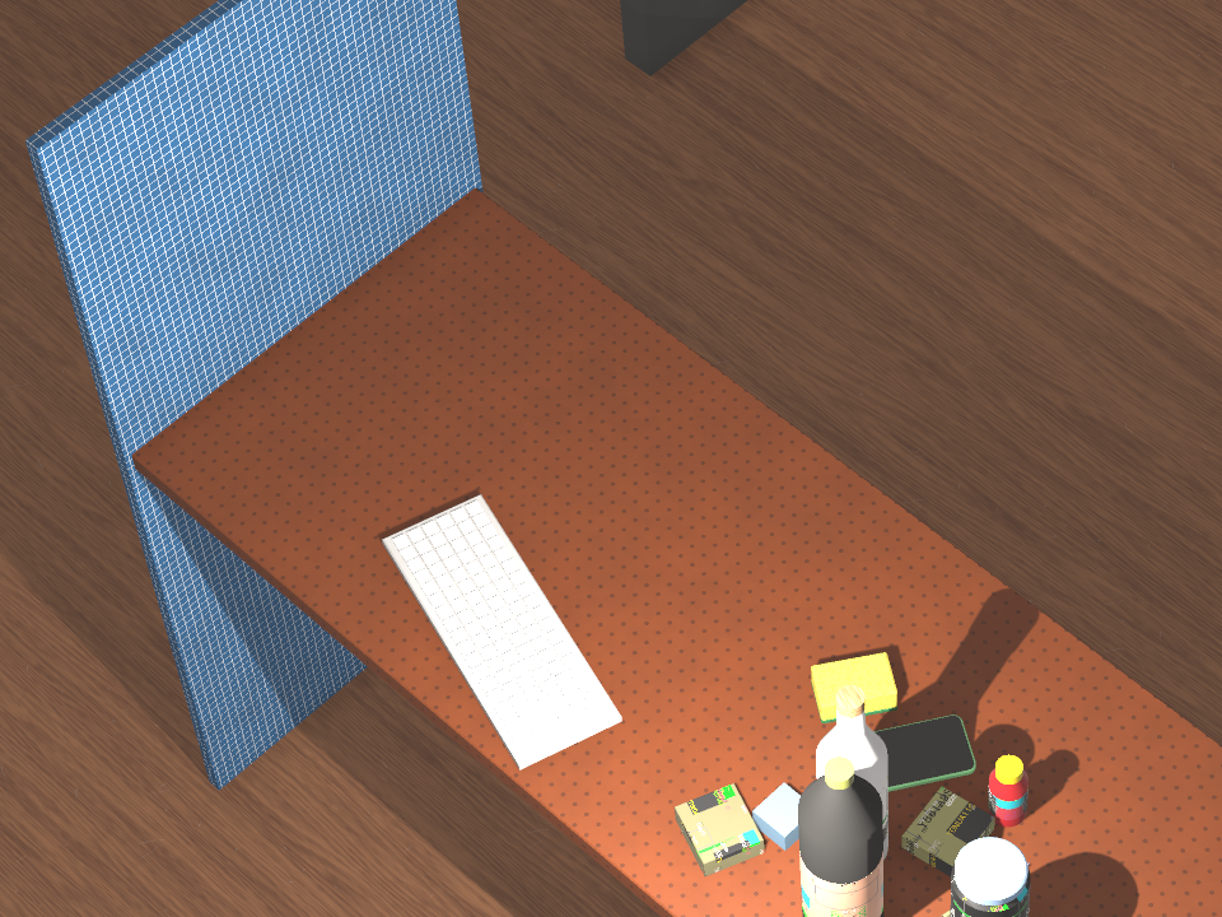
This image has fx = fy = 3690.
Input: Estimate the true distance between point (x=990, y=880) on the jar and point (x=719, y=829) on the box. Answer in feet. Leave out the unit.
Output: 1.1
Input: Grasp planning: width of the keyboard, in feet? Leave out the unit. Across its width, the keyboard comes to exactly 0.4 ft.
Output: 0.4
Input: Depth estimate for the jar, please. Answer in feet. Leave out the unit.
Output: 12
